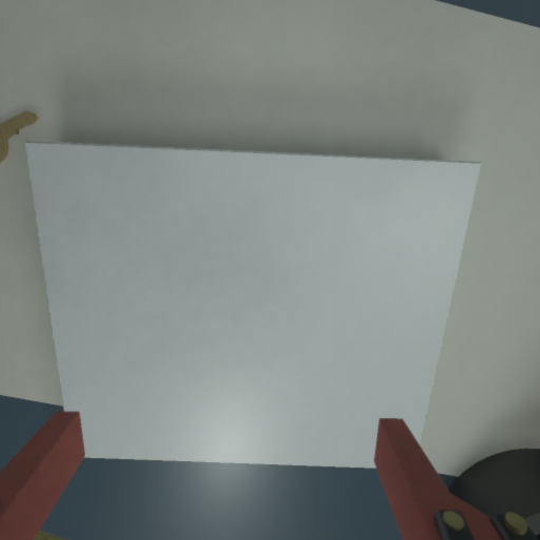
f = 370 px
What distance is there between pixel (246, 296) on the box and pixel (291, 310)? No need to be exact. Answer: About 3 centimetres
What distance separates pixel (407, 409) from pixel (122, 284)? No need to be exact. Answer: About 18 centimetres
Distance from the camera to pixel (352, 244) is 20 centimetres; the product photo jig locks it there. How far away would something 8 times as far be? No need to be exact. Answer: 160 centimetres
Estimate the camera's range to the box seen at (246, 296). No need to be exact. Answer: About 21 centimetres
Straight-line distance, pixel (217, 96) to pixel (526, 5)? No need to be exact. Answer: About 17 centimetres
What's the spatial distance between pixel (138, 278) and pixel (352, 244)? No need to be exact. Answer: About 12 centimetres
